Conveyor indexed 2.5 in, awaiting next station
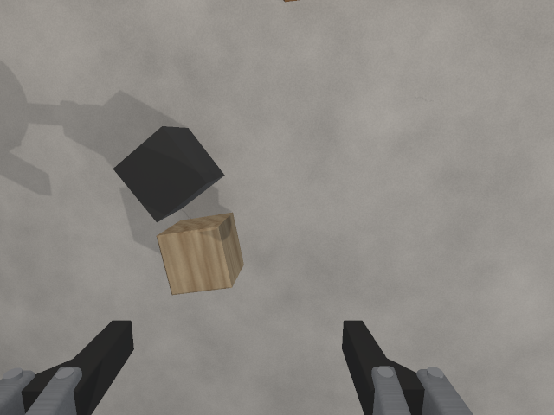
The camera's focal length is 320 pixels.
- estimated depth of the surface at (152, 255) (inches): 8.3
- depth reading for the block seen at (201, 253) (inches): 6.6
